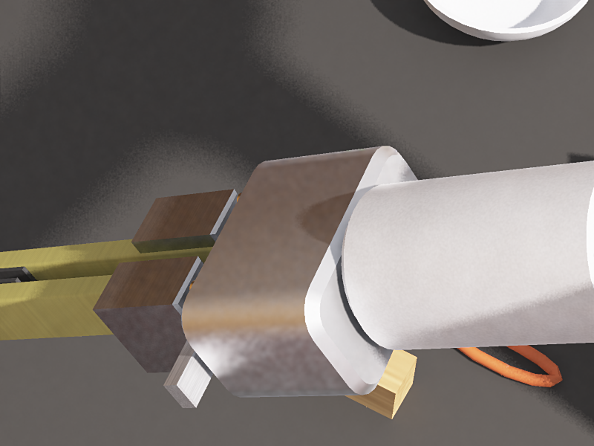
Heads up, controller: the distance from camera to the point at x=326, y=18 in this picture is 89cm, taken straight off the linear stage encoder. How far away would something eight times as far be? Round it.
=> 712cm
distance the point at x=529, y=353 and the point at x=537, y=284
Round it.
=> 37cm
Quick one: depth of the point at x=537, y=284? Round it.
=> 42cm
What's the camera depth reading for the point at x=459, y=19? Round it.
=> 85cm
